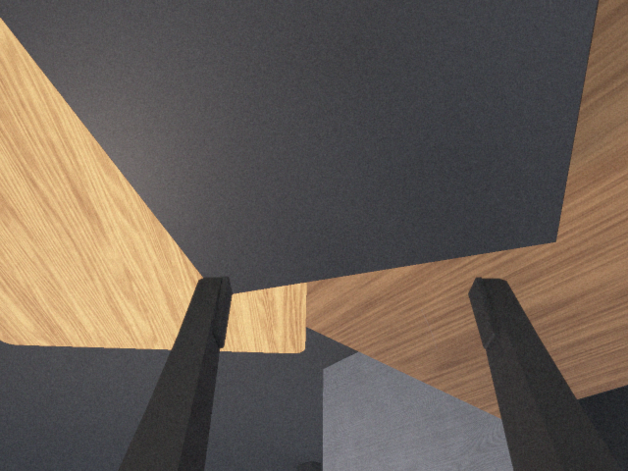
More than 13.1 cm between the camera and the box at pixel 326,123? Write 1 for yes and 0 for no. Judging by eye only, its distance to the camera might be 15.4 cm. 1
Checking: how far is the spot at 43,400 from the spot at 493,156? 259.3 cm
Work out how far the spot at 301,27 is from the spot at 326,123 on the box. 3.8 cm
